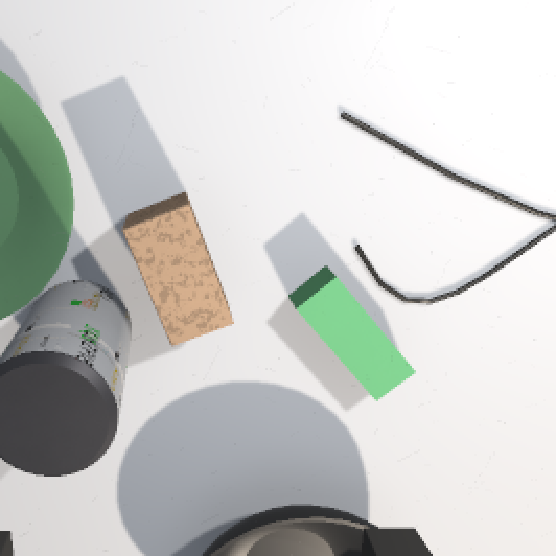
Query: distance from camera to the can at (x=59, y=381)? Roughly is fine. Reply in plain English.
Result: It's about 26 centimeters away.
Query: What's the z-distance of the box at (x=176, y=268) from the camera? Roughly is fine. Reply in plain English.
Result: Depth: 33 centimeters.
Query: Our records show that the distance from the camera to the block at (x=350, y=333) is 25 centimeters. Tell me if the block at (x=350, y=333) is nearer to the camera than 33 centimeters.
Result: yes
